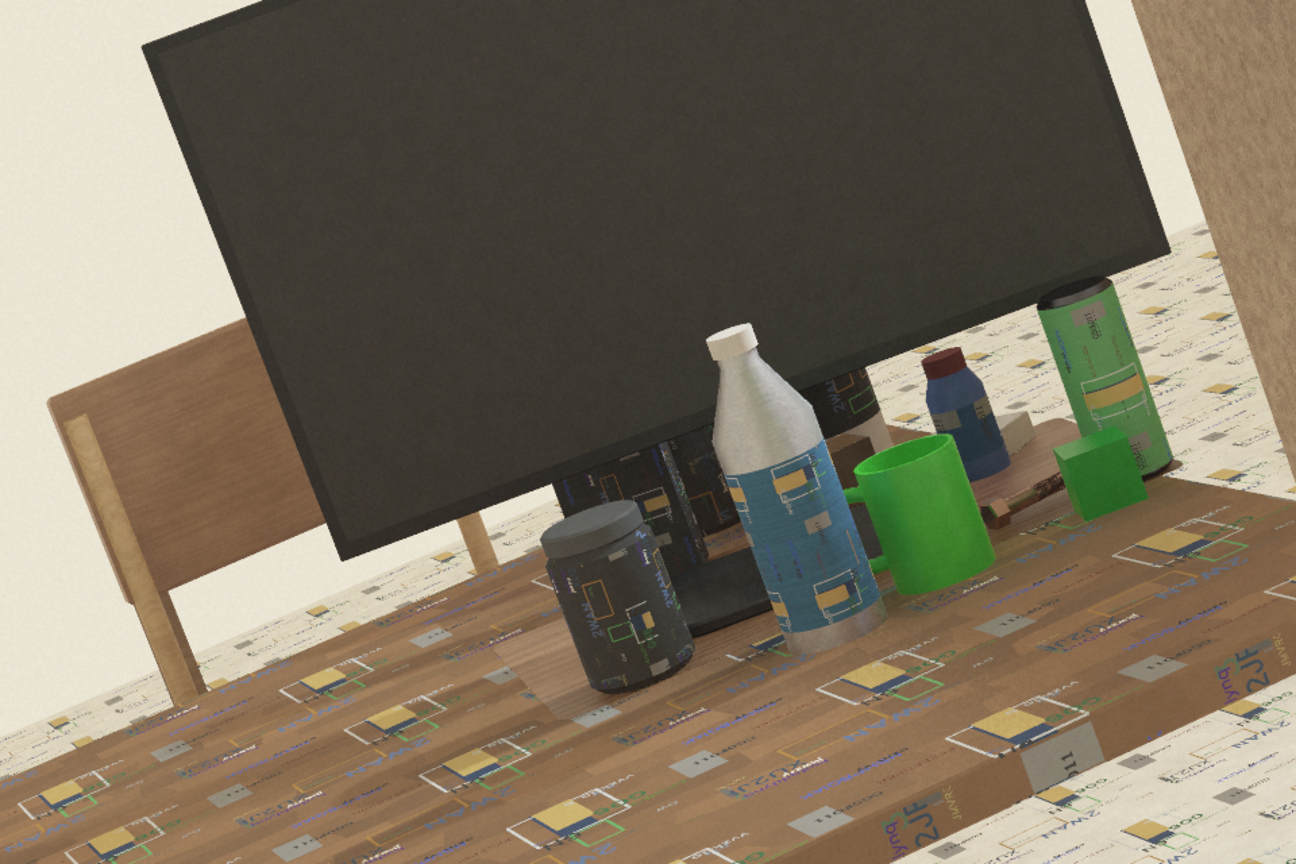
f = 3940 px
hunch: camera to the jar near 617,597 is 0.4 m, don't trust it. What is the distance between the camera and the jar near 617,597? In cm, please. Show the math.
Physical span ≈ 7.3 cm
Edge pixels: (564, 617), (669, 577)
Span in pixels = sqrt((669 - 564)^2 + (617 - 577)^2) = 112 px
Distance = focal length * physical span / span in pixels = 3940 * 7.3 / 112 = 256.8 cm
